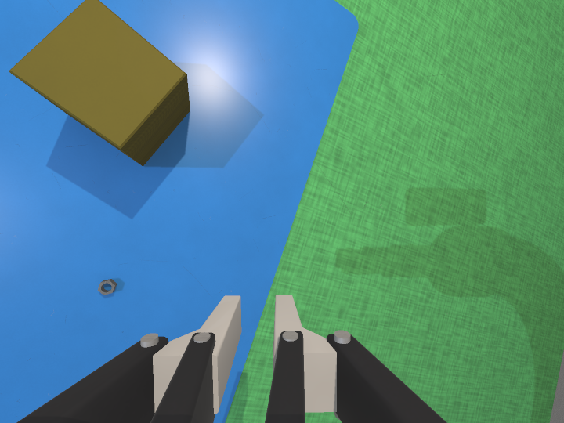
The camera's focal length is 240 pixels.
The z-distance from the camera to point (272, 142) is 9 inches.
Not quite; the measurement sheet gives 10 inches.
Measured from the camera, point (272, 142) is 10 inches away.
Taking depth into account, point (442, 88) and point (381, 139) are 5 inches apart.
